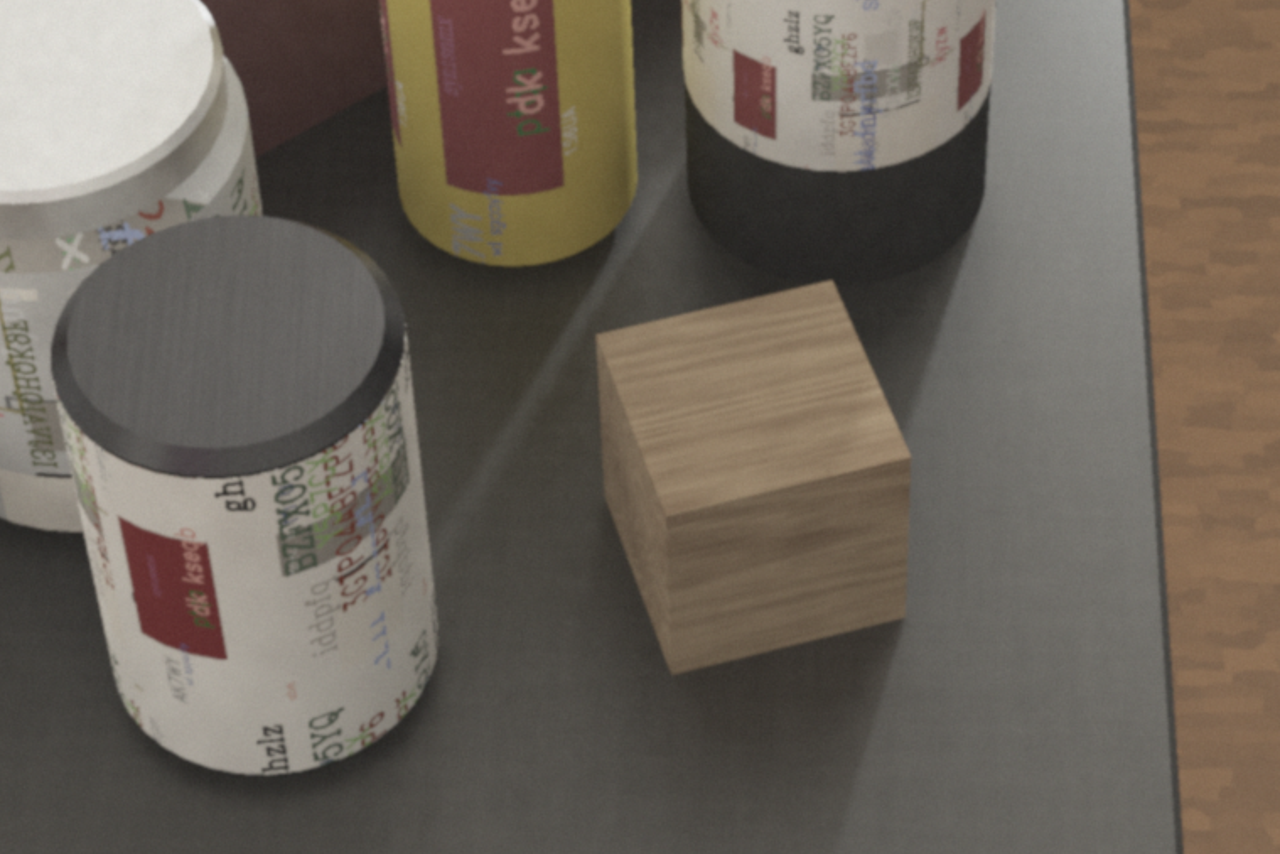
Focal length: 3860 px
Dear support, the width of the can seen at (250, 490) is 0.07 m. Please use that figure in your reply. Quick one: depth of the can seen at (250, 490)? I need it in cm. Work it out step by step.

Actual span ≈ 7.0 cm (your figure)
Opposite edges: (85, 530), (419, 460)
Span in pixels = √((419 - 85)² + (530 - 460)²) = 341 px
Depth = focal length × actual span / span in pixels = 3860 × 7.0 / 341 = 79.2 cm
